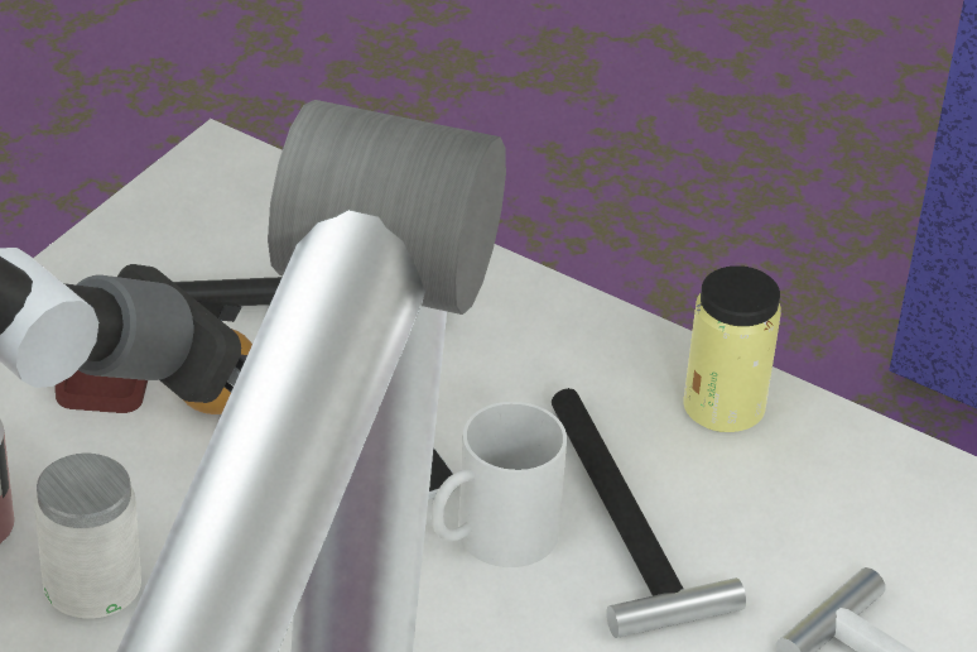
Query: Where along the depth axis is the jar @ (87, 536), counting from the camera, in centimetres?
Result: 204 centimeters
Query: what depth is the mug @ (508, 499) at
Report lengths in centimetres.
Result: 210 centimeters
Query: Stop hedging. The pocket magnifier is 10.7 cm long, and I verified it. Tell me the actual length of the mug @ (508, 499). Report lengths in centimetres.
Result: 13 centimeters
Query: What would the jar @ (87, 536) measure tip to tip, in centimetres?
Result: 13 centimeters
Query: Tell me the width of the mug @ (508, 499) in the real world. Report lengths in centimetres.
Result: 9 centimeters
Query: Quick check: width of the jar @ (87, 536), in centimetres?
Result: 8 centimeters
